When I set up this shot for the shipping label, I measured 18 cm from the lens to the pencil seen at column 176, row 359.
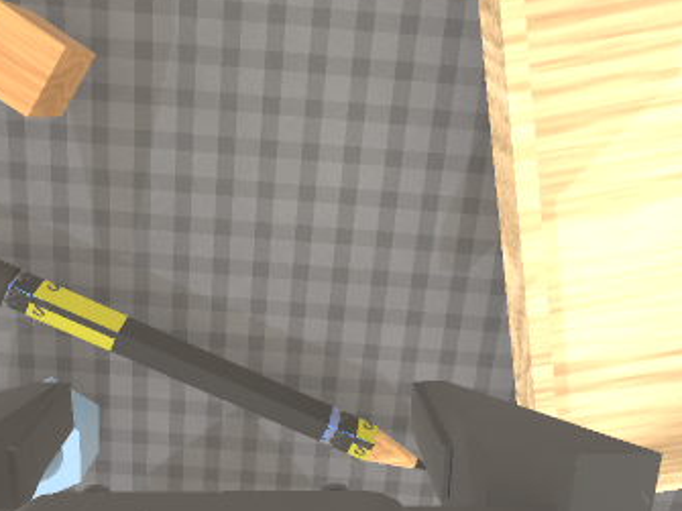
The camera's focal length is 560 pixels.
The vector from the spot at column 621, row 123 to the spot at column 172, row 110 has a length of 14 cm.
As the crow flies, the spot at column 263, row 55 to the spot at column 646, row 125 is 12 cm.
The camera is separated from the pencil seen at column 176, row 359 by 18 cm.
